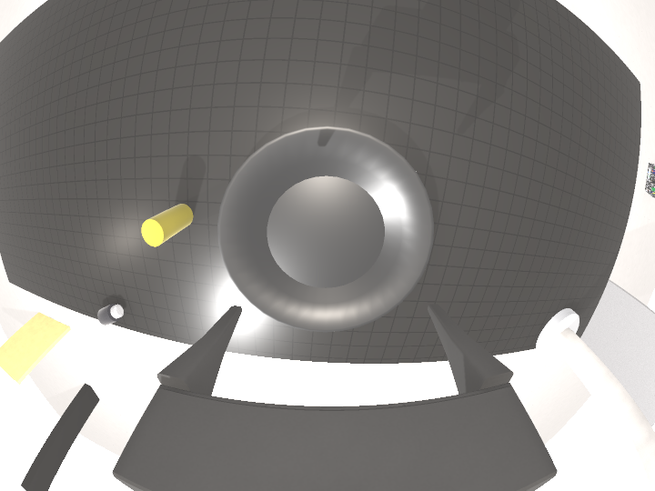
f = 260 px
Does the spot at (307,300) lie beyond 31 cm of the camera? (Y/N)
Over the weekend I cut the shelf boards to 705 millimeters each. N
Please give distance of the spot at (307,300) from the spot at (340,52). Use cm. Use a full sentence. The 3D distance between the spot at (307,300) and the spot at (340,52) comes to 22.3 cm.
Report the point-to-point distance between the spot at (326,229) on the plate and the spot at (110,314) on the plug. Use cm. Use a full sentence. The Euclidean distance from the spot at (326,229) on the plate to the spot at (110,314) on the plug measures 28.8 cm.
